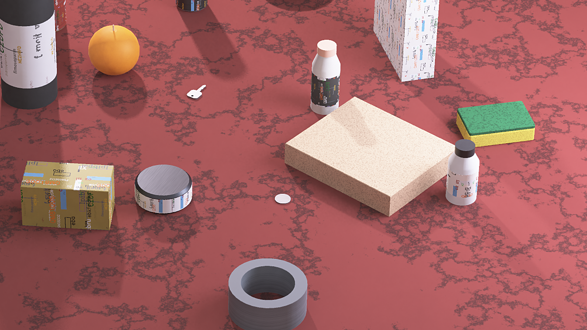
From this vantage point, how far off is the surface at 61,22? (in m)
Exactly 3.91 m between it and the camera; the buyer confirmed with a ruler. 3.91 m
